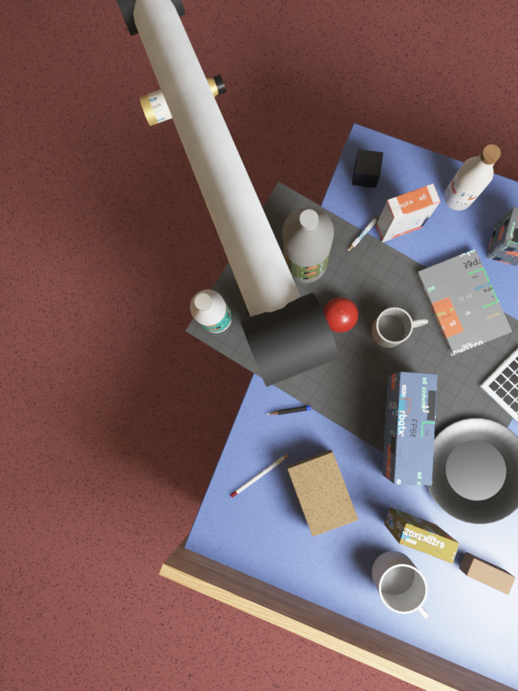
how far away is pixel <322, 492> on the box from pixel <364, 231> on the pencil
roughly 530 millimeters
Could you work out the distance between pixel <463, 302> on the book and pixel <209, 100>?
roughly 772 millimeters
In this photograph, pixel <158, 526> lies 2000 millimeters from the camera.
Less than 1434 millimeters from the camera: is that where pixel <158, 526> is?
nope
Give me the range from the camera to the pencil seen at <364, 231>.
roughly 1409 millimeters
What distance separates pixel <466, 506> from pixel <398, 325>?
roughly 390 millimeters
